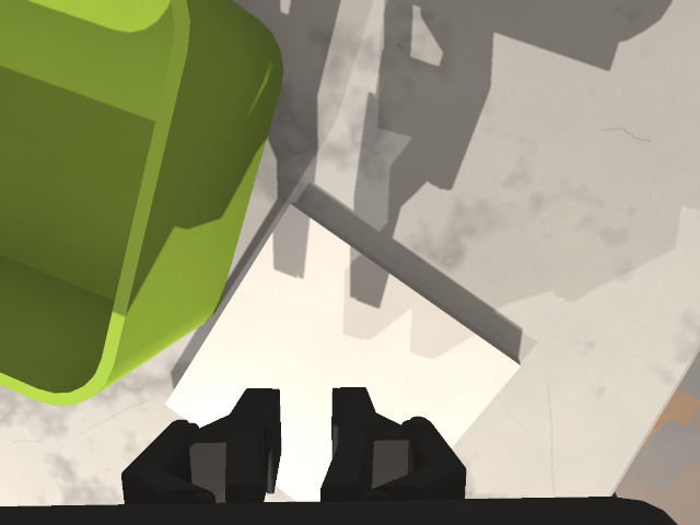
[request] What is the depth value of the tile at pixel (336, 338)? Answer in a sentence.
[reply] Measured from the camera, the tile at pixel (336, 338) is 185 mm away.
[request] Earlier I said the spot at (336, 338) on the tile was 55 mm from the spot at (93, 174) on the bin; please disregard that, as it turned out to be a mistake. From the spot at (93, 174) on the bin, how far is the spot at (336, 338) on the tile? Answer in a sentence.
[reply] Measured point to point, the spot at (93, 174) on the bin and the spot at (336, 338) on the tile are 108 mm apart.
